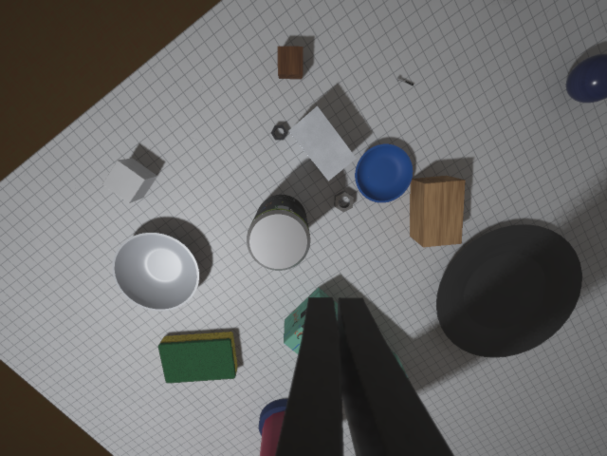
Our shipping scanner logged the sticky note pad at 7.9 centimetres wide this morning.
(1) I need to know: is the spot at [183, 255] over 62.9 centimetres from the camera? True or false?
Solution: false
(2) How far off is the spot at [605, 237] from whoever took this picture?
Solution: 48.8 centimetres
